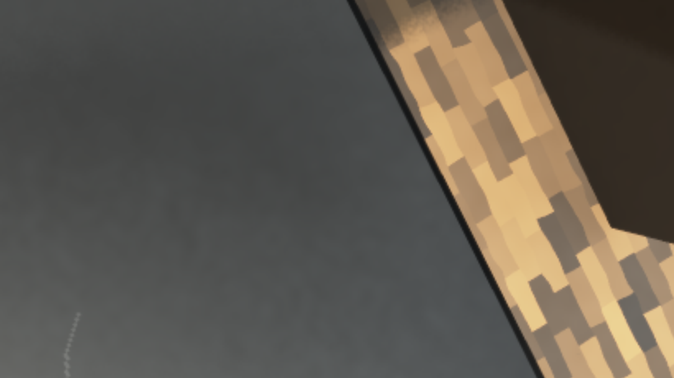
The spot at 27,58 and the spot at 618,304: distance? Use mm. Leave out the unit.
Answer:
949
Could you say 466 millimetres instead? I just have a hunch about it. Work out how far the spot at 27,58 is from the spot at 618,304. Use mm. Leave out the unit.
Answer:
949
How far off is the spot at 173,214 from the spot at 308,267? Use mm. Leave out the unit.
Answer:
28
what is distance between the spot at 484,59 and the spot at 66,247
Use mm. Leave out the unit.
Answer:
831
